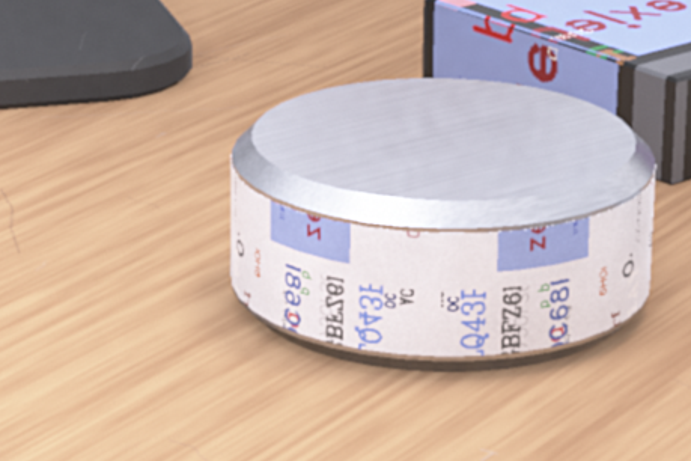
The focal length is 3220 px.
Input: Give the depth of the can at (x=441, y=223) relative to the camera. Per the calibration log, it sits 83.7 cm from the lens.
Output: Relative to the camera, the can at (x=441, y=223) sits at a depth of 83.7 cm.
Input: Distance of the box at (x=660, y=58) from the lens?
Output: The camera is separated from the box at (x=660, y=58) by 100.7 cm.
